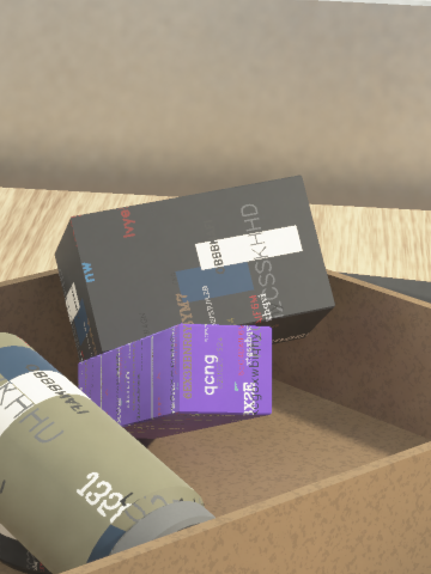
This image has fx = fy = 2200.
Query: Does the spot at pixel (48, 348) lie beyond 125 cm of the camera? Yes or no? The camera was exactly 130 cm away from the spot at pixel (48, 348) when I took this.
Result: Yes.
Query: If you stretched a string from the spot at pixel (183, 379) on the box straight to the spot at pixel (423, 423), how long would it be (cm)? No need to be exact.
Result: Measured point to point, the spot at pixel (183, 379) on the box and the spot at pixel (423, 423) are 27 cm apart.
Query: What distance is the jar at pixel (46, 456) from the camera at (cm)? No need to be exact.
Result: The jar at pixel (46, 456) is at a depth of 100 cm.
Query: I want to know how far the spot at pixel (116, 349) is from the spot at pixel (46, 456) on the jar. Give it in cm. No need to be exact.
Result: From the spot at pixel (46, 456) on the jar to the spot at pixel (116, 349) it is 18 cm.
